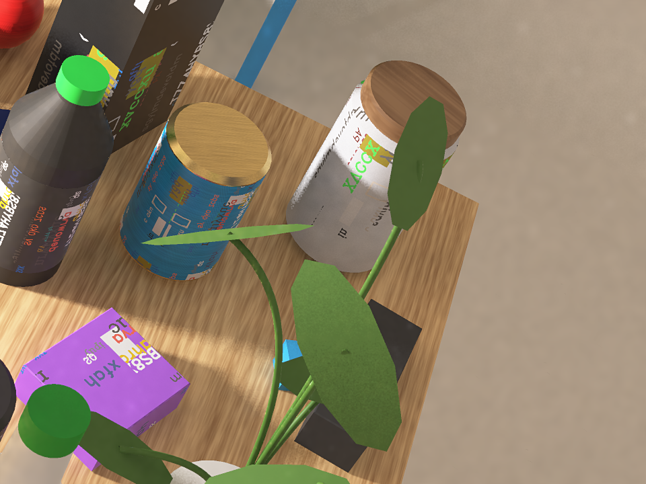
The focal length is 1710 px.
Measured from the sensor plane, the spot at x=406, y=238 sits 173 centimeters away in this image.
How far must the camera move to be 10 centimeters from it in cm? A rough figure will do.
163 centimeters
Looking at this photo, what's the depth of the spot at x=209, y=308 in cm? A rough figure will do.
157 centimeters
